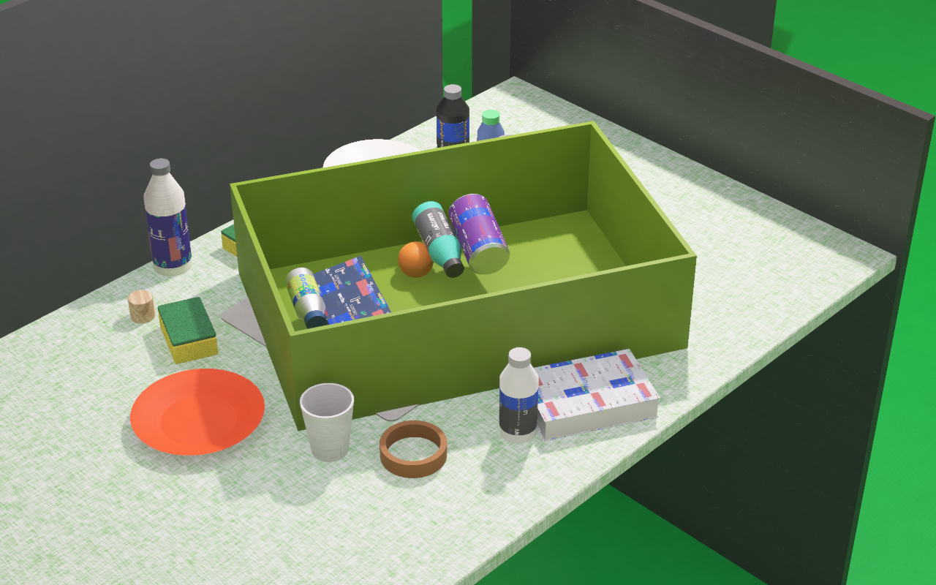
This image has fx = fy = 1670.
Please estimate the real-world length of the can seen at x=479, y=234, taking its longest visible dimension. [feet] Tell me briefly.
The overall length of the can seen at x=479, y=234 works out to 0.4 feet.
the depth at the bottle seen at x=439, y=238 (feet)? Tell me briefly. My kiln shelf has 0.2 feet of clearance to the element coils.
The z-distance from the camera to the bottle seen at x=439, y=238 is 8.5 feet.
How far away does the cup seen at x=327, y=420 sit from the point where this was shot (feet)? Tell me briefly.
The cup seen at x=327, y=420 sits 7.4 feet from the camera.
